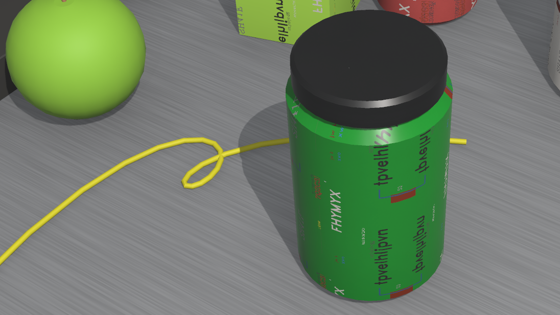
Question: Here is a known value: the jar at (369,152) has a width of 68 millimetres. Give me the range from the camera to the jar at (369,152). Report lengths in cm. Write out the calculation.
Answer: Real size ~ 6.8 cm, as given
Edges: (290, 155), (448, 155)
Size in the image = 448 - 290 = 158 px
Focal length ~ 1030 px
Depth = focal length * real size / size in the image = 1030 * 6.8 / 158 = 44.3 cm
